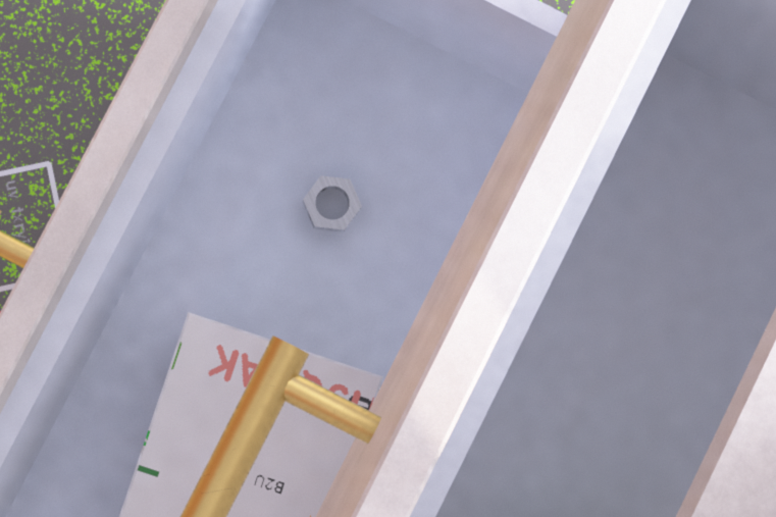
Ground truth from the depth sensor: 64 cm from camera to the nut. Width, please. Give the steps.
Distance ≈ 64.0 cm (given)
Edges: (311, 188), (352, 218)
Size in pixels = sqrt((352 - 311)^2 + (218 - 188)^2) = 51 px
Focal length ≈ 1940 px
Physical size = distance * size in pixels / focal length = 64.0 * 51 / 1940 = 1.7 cm
